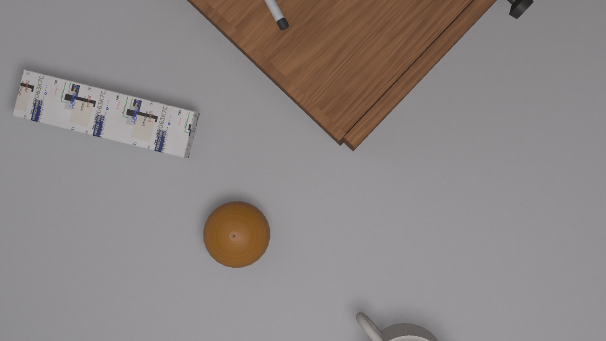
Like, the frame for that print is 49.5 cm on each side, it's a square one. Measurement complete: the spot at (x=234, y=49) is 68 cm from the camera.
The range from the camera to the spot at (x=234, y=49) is 68 cm.
